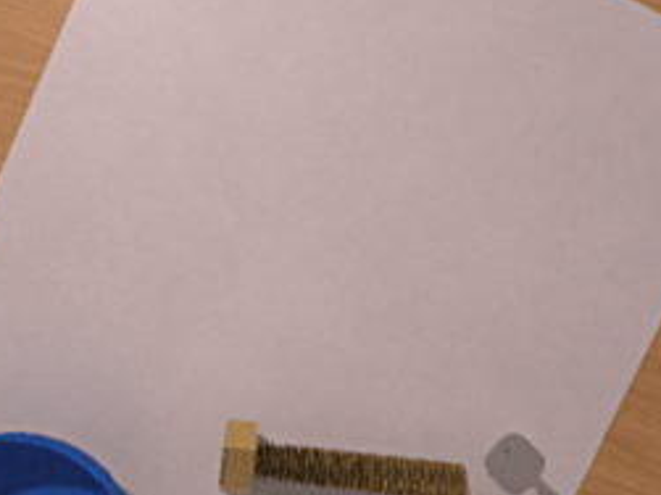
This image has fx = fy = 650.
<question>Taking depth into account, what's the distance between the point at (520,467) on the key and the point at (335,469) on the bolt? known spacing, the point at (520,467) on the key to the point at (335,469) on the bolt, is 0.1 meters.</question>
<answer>0.1 meters</answer>
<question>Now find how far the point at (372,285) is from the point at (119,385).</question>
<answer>0.14 meters</answer>
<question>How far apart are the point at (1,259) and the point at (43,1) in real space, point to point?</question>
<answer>0.131 meters</answer>
